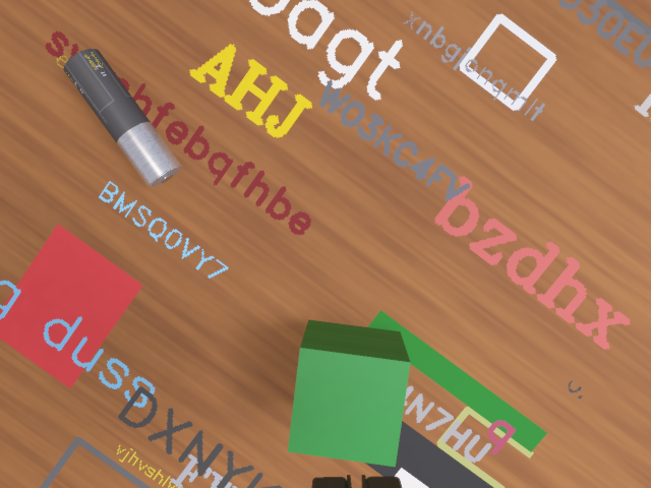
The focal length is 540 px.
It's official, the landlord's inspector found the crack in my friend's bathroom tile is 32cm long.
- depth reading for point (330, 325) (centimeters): 25.9
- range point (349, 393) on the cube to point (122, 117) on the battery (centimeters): 15.7
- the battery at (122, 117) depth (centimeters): 24
